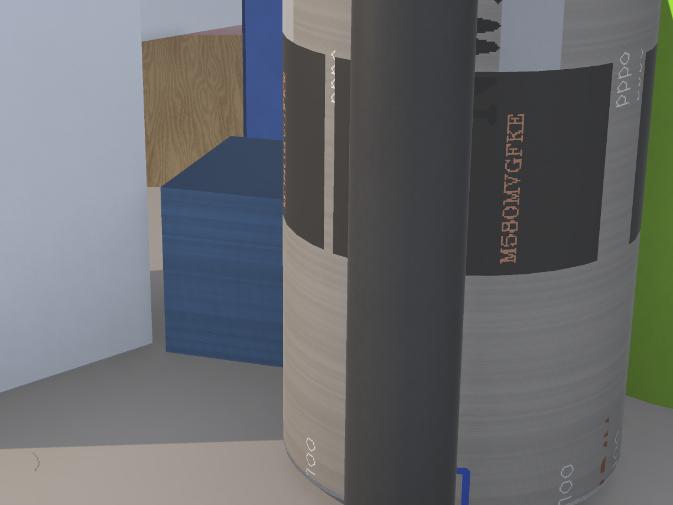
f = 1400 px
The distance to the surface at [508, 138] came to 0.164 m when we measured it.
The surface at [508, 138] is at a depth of 0.164 m.
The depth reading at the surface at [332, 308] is 0.179 m.
